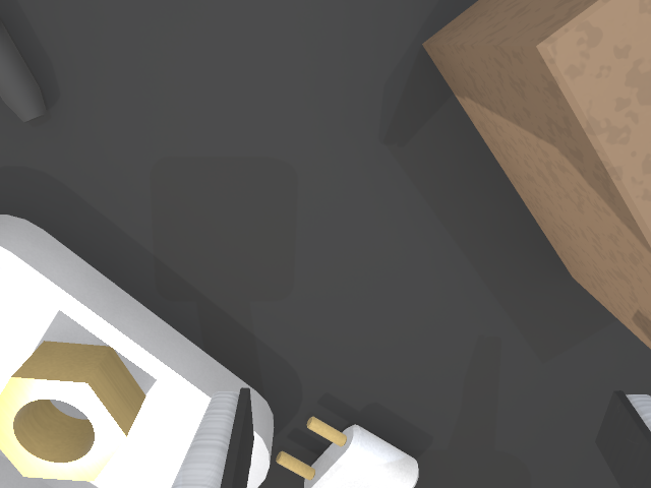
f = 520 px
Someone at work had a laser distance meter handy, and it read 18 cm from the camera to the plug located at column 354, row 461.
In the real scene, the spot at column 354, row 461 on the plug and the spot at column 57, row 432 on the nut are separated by 10.2 cm, point to point.
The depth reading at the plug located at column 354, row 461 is 18 cm.
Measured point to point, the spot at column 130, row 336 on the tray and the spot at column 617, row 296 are 13.4 cm apart.
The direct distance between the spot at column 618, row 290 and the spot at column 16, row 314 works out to 17.6 cm.
